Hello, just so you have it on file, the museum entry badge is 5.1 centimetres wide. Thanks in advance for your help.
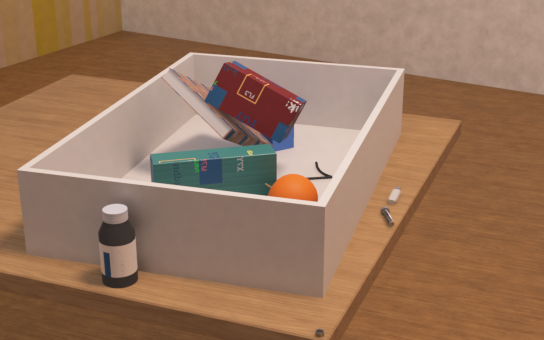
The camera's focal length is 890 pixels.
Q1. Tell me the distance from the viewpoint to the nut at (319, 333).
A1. Approx. 98.7 centimetres.

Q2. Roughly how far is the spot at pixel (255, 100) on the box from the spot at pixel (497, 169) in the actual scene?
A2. Approx. 207.3 centimetres.

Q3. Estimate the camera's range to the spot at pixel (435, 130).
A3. Approx. 161.5 centimetres.

